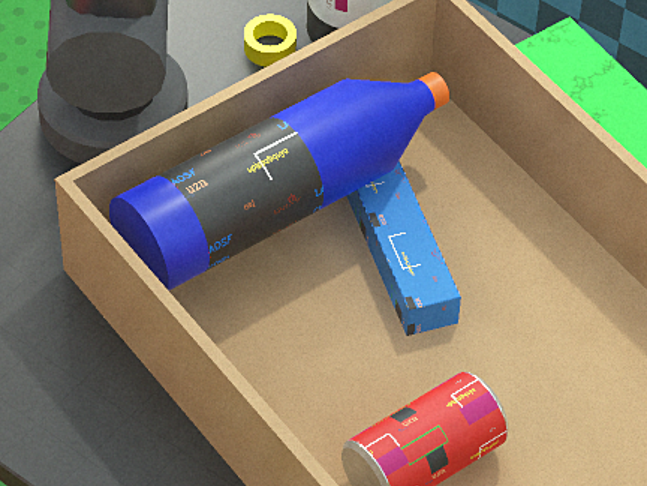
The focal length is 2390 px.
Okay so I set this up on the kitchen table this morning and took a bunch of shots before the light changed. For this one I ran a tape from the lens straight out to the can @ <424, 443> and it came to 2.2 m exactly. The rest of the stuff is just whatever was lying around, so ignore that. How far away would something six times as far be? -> 13.2 m
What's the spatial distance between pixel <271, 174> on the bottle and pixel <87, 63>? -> 0.23 m
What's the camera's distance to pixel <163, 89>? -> 2.52 m
